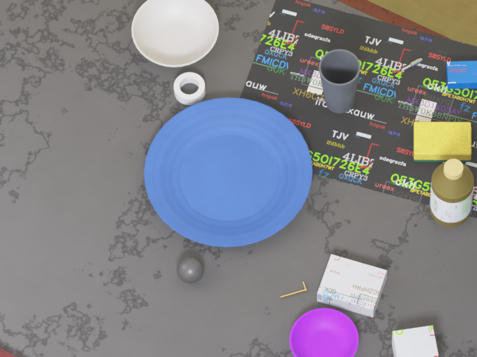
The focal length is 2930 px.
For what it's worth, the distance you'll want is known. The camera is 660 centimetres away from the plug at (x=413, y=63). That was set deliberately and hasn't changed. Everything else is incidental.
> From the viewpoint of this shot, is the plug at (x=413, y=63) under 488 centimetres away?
No.
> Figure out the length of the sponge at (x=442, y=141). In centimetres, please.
13 centimetres.
